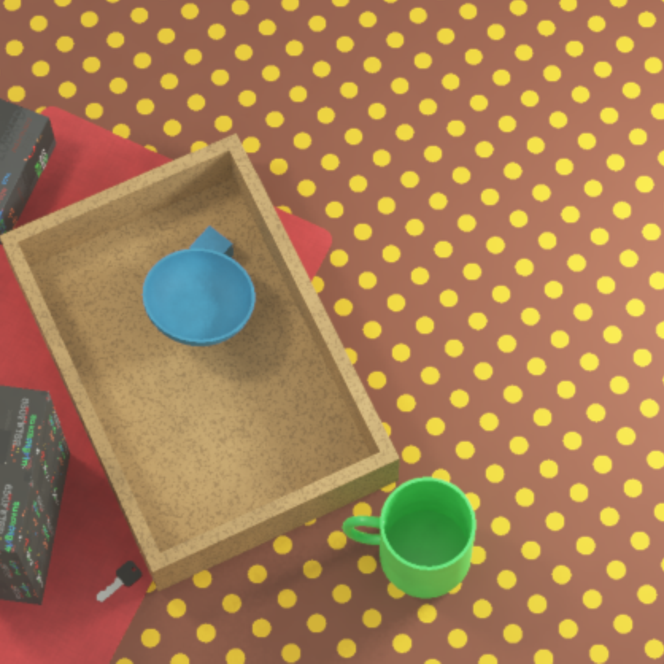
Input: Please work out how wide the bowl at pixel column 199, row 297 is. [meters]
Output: Around 0.11 metres across.
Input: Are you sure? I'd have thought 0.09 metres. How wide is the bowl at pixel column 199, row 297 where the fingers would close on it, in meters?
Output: Around 0.11 metres, I'd say.
